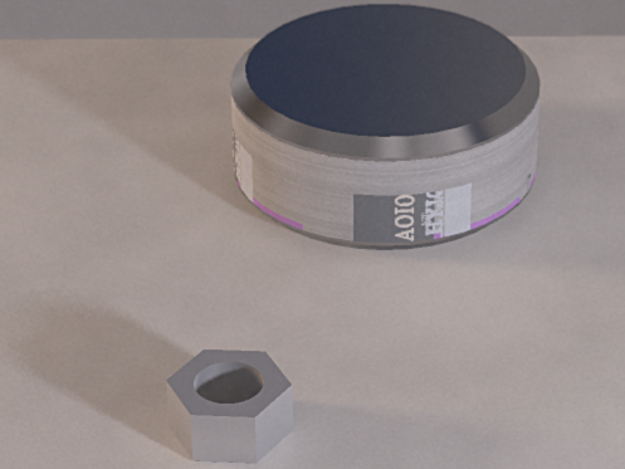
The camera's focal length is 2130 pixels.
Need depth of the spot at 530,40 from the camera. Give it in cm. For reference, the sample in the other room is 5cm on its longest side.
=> 67.1
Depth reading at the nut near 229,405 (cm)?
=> 49.2
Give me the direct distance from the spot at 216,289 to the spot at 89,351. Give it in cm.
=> 4.1
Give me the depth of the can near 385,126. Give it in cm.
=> 55.6
